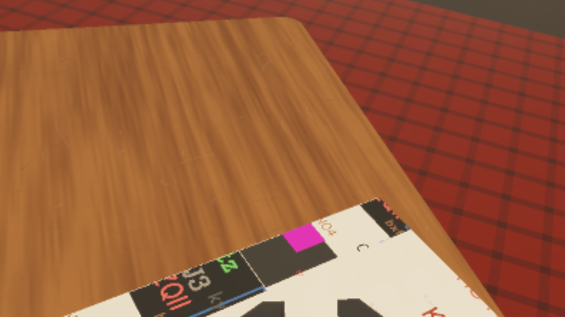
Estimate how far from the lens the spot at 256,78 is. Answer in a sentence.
The camera is 420 mm from the spot at 256,78.

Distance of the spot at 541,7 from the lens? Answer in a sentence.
That's 2158 mm.

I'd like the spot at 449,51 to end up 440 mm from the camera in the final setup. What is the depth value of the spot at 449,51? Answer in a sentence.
I'd say 473 mm.

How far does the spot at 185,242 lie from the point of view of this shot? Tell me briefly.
303 mm, roughly.

